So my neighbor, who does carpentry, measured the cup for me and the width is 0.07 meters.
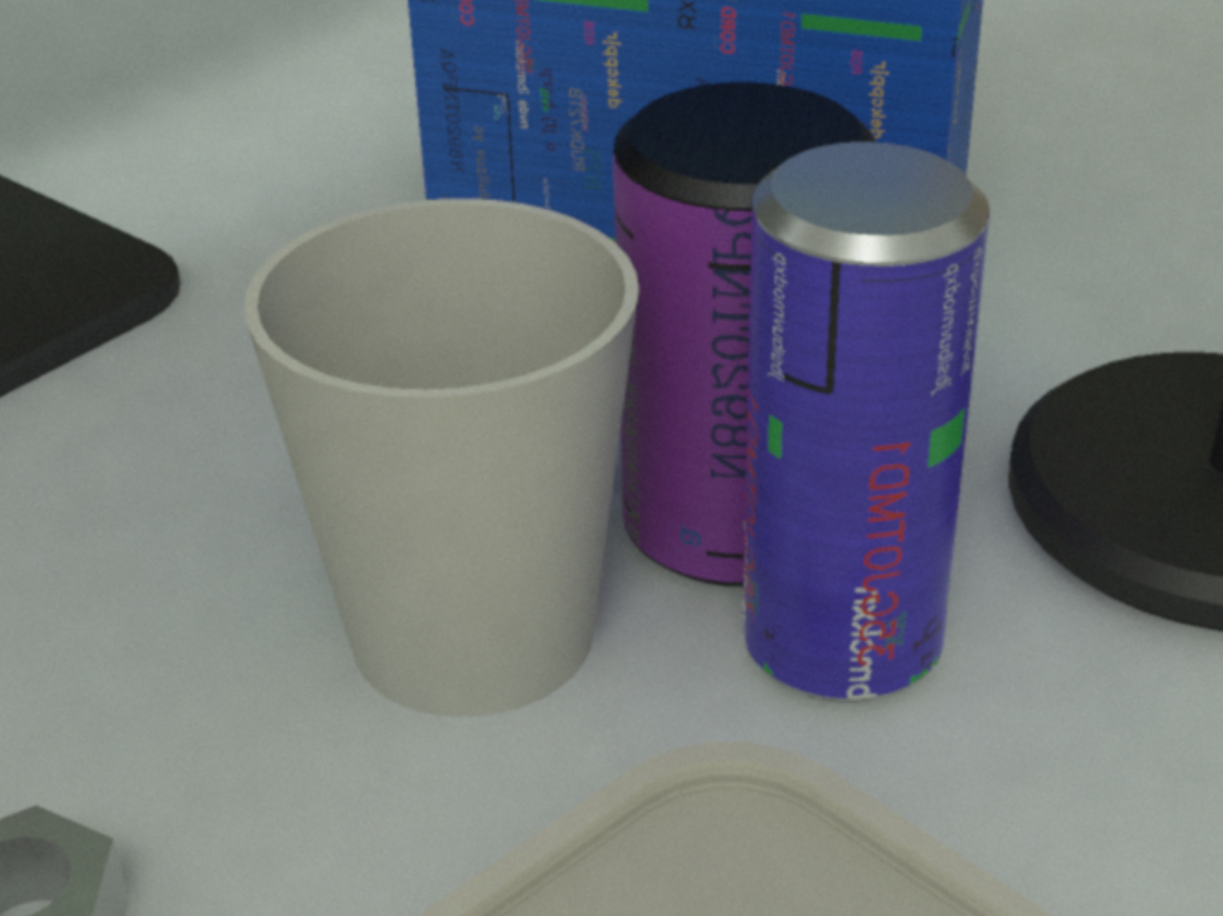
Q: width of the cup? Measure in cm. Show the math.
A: Real size ≈ 7.0 cm (given)
There's nothing to calculate: the width is 7.0 cm.
